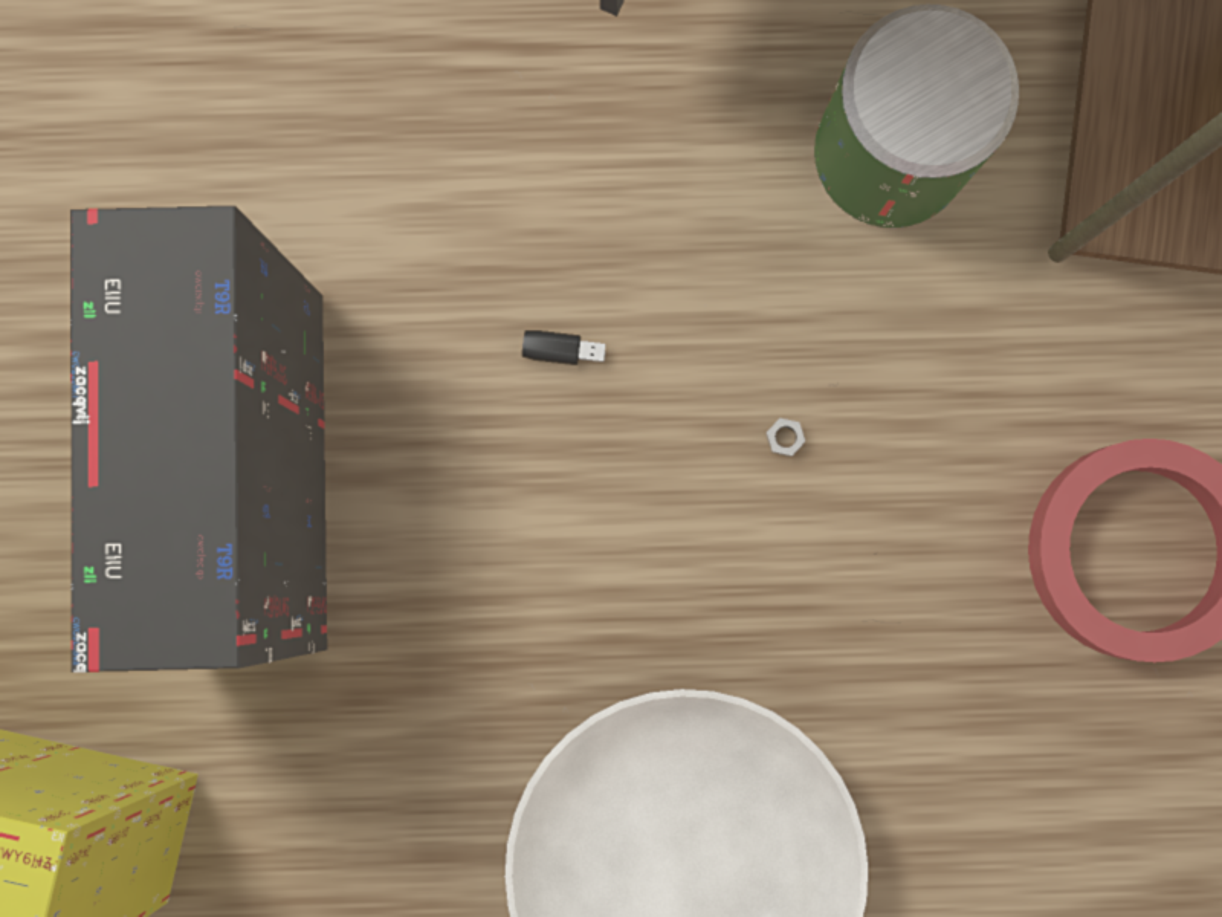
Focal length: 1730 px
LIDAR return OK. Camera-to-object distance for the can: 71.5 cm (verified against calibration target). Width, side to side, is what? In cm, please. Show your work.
Depth = 71.5 cm (your figure)
Edge pixels: (839, 80), (991, 155)
Size in pixels = √((991 − 839)² + (155 − 80)²) = 169 px
True size = depth × size in pixels ÷ focal length = 71.5 × 169 ÷ 1730 = 7.0 cm
